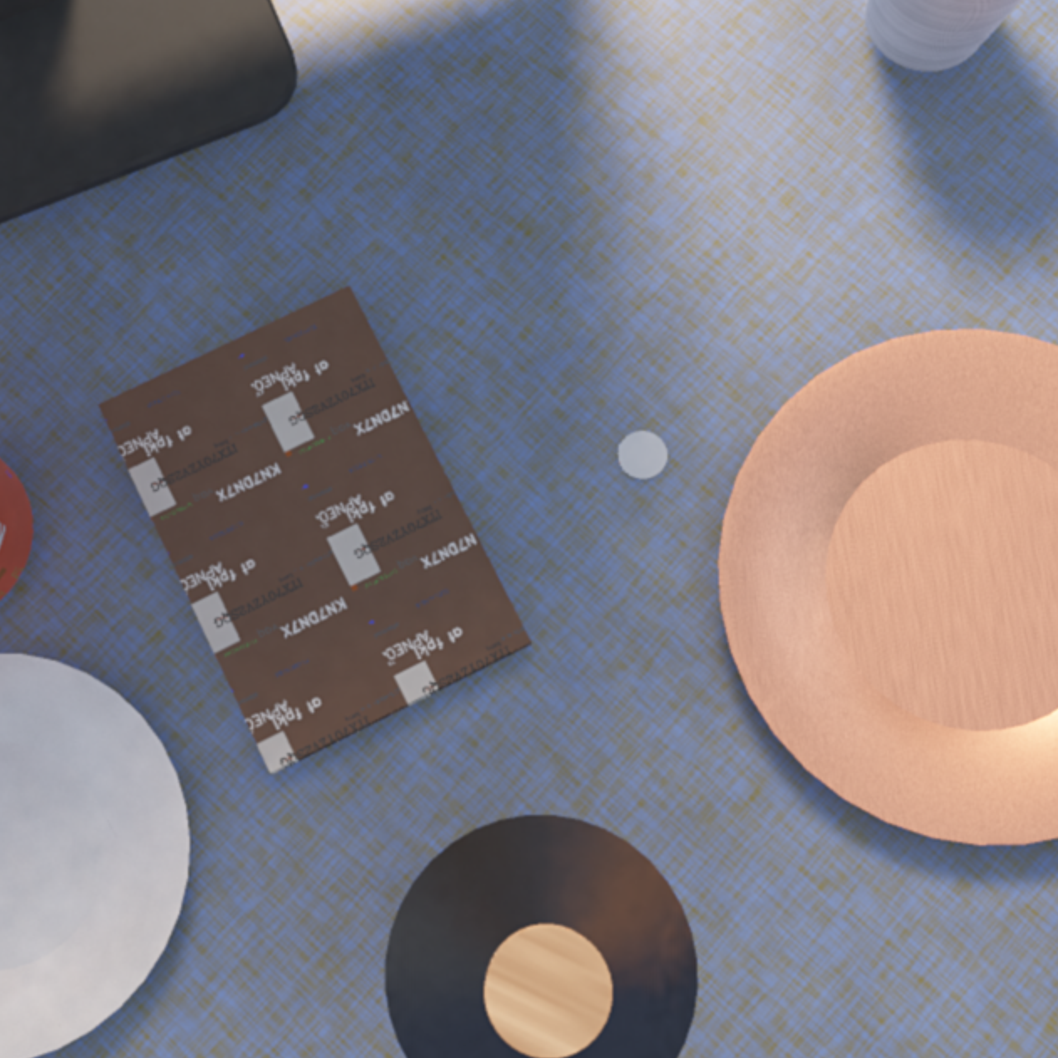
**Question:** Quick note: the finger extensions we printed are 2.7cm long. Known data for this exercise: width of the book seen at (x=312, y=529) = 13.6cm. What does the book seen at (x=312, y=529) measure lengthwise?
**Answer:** 20.1cm.

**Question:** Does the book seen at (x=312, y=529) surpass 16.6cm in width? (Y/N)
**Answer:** N.

